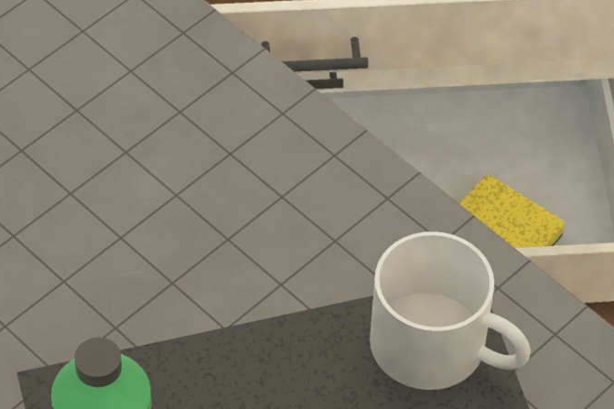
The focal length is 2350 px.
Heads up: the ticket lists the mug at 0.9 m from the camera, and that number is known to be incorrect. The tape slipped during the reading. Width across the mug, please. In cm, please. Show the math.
Distance from the camera ≈ 164.6 cm
Edge pixels: (370, 326), (492, 293)
Span in the image = √((492 - 370)² + (326 - 293)²) = 126 px
Real span = distance from the camera × span in the image / focal length = 164.6 × 126 / 2350 = 8.8 cm
